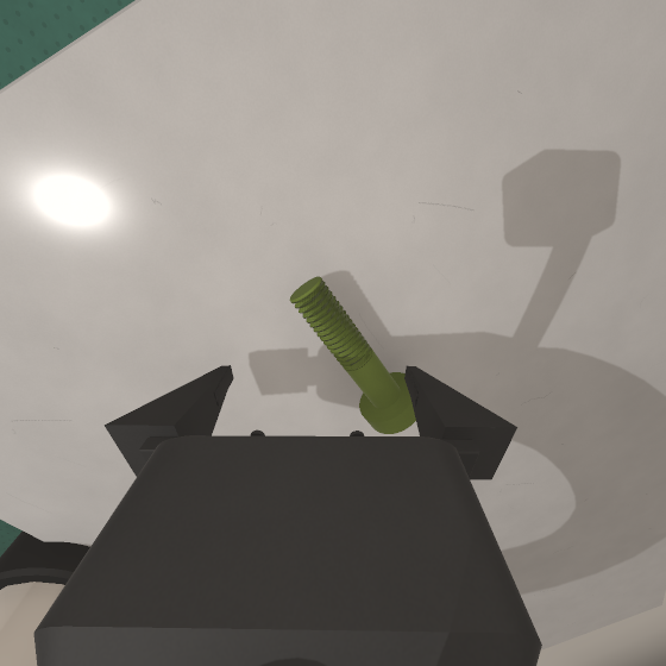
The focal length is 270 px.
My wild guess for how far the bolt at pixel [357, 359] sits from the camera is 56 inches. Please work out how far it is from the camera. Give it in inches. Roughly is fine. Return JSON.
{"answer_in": 6}
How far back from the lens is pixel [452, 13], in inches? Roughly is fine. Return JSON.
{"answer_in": 4}
